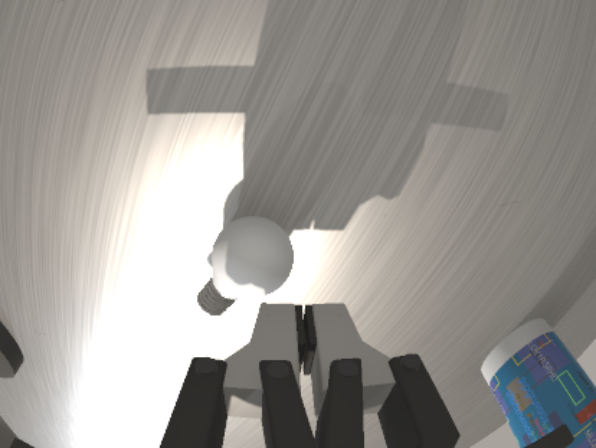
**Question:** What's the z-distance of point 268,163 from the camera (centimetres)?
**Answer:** about 9.6 cm

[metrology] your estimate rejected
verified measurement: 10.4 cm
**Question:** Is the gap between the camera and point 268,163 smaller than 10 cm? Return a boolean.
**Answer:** false

